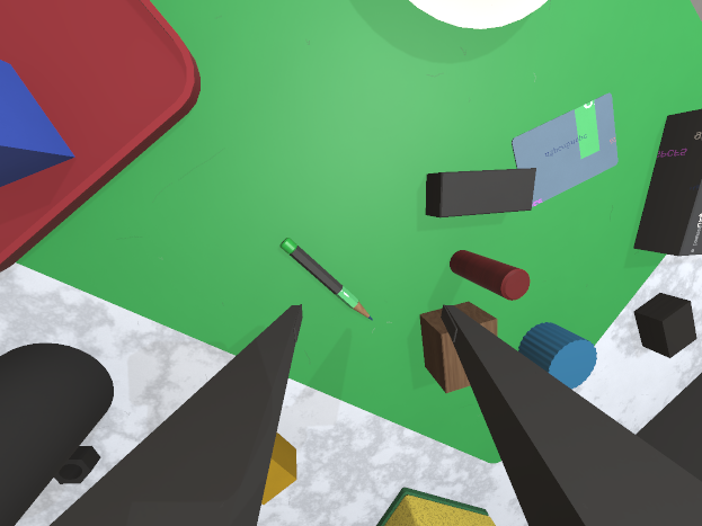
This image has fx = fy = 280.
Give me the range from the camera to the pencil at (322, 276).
7.2 inches.

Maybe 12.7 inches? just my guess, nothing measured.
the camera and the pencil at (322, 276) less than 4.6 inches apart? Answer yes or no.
No.

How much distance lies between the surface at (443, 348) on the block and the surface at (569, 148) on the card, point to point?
6.9 inches.

